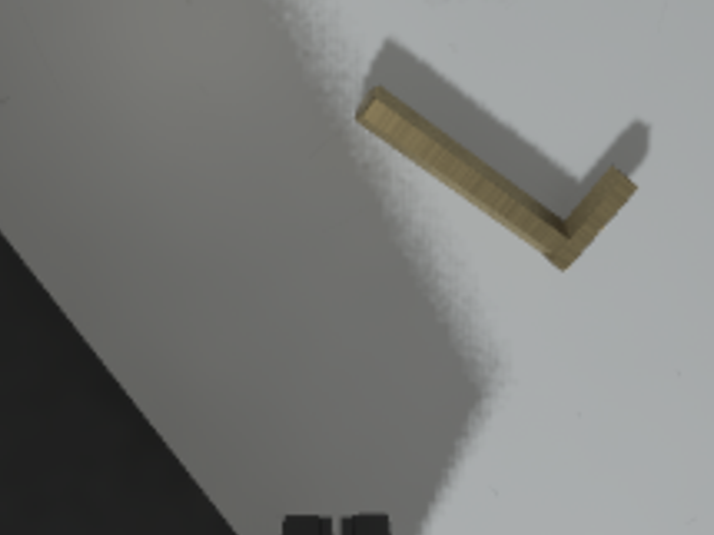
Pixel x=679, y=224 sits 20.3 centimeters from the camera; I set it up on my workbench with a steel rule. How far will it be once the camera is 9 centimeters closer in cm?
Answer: 11.3
